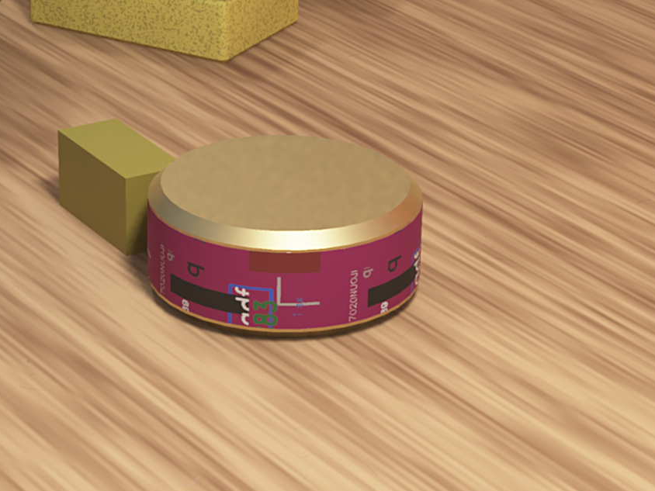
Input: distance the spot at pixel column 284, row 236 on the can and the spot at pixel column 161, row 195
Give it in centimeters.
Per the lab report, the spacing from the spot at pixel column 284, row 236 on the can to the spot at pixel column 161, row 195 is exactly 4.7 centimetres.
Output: 4.7 centimetres
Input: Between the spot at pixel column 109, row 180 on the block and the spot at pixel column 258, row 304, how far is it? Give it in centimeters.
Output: 8.5 centimetres
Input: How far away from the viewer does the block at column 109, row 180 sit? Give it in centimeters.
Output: 80.1 centimetres
